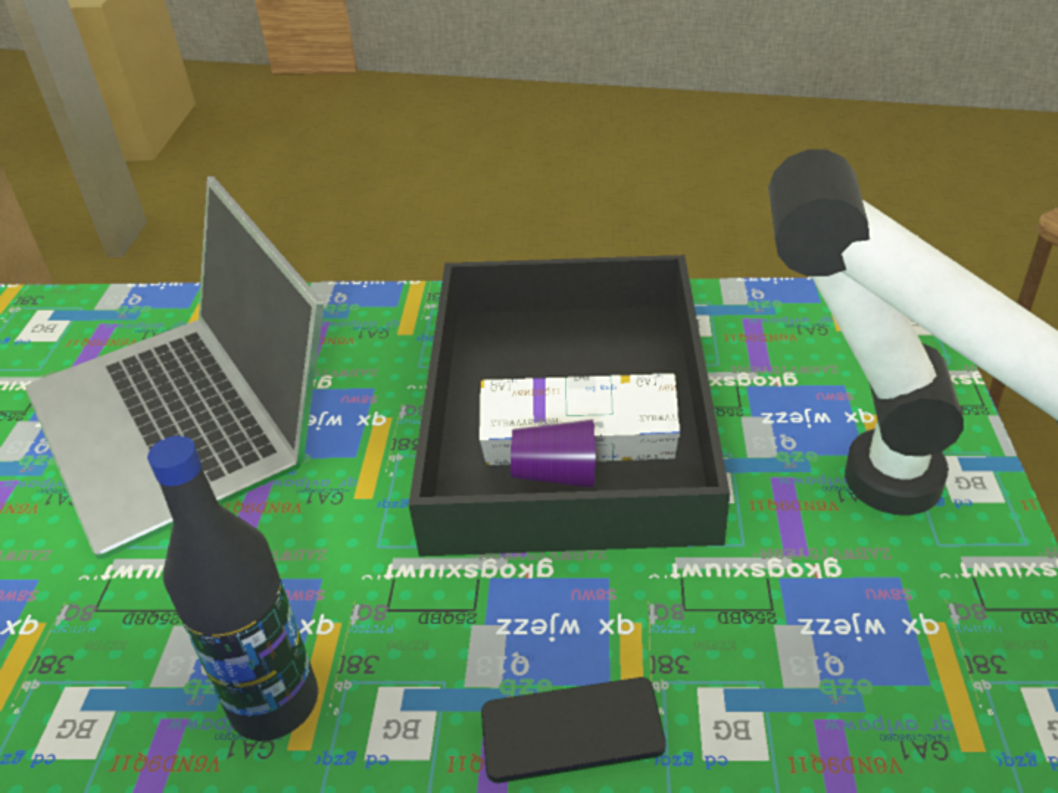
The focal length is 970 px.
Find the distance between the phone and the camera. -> 80.1 centimetres
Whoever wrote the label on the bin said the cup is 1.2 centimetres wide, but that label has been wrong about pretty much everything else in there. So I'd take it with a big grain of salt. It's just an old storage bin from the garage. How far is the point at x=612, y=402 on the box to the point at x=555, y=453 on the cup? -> 10.7 centimetres
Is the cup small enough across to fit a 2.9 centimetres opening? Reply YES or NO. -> NO
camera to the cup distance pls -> 92.7 centimetres
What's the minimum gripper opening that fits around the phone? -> 6.8 centimetres
